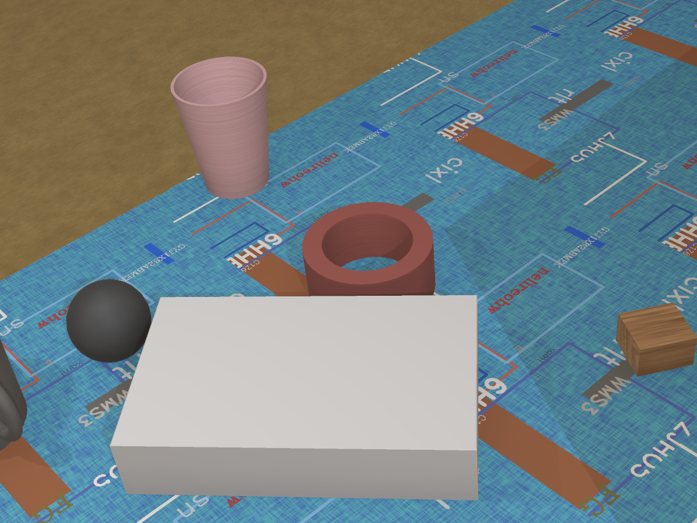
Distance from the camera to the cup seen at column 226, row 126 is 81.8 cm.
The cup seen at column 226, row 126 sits 81.8 cm from the camera.
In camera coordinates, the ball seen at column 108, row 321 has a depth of 69.9 cm.
